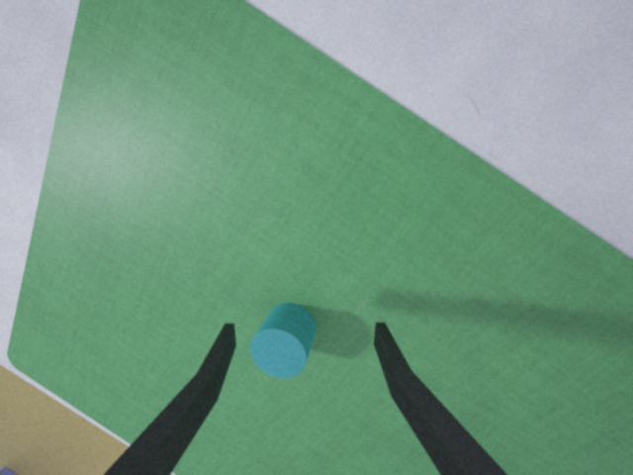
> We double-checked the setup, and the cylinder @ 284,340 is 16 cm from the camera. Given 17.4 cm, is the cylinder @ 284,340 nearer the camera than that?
yes
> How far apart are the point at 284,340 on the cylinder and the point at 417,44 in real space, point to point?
15.7 cm
